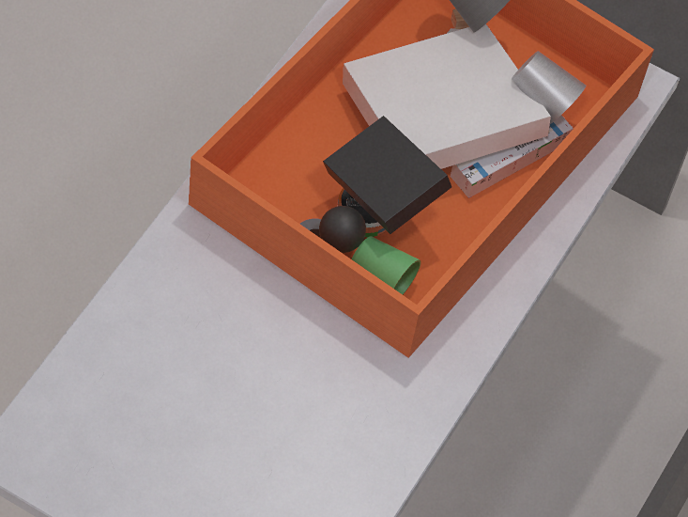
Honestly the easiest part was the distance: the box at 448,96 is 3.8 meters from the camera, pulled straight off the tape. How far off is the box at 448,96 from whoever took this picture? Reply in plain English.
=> I'll go with the given 3.8 meters.
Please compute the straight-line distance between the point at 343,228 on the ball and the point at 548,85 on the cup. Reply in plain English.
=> Straight line: 0.46 meters.
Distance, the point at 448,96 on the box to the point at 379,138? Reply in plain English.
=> Straight line: 0.18 meters.
